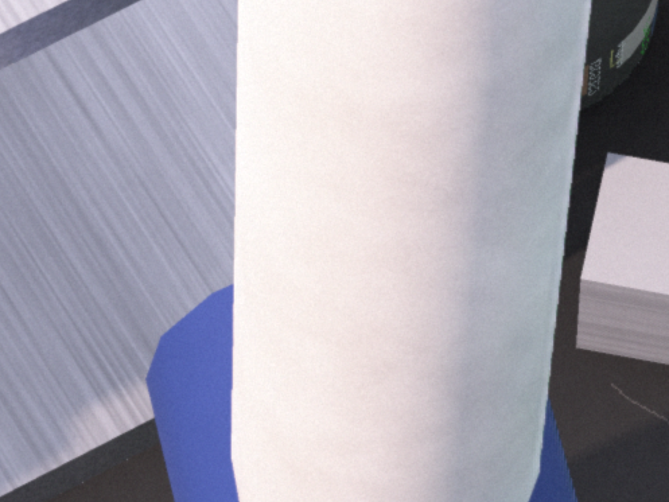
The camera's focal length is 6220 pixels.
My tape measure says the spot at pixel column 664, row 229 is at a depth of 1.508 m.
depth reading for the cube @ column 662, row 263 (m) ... 1.504
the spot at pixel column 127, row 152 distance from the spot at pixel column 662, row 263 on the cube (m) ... 0.139
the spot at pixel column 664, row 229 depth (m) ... 1.508
